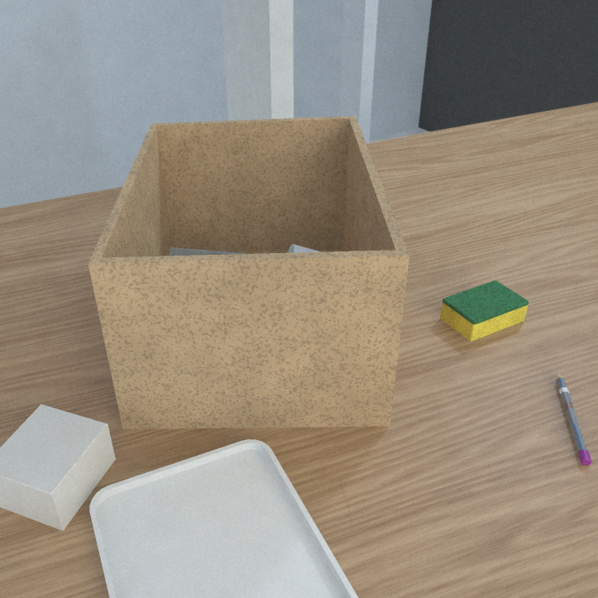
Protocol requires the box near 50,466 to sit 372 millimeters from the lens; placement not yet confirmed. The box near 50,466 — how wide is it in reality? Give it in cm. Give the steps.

Depth ≈ 63.1 cm
Opposite edges: (11, 435), (90, 493)
Apparent size = √((90 − 11)² + (493 − 435)²) = 98 px
Focal length ≈ 630 px
Real size = depth × apparent size / focal length = 63.1 × 98 / 630 = 9.8 cm
